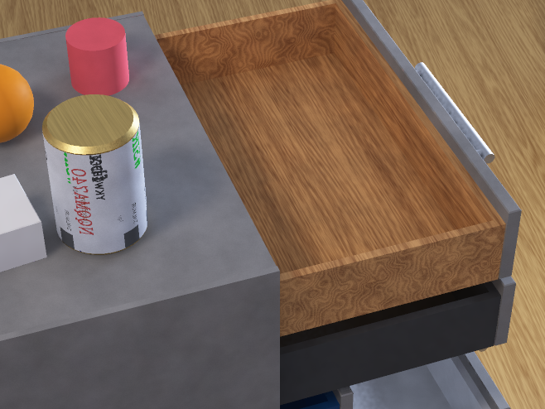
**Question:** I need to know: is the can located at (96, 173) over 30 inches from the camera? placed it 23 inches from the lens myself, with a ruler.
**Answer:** no

